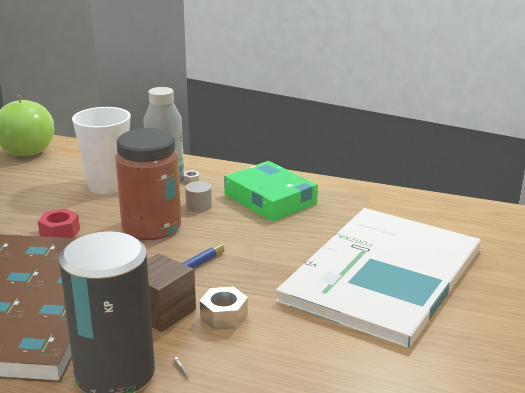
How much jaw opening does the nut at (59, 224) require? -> ~44 mm
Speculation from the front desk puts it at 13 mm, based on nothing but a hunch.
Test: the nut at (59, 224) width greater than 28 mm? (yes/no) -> yes
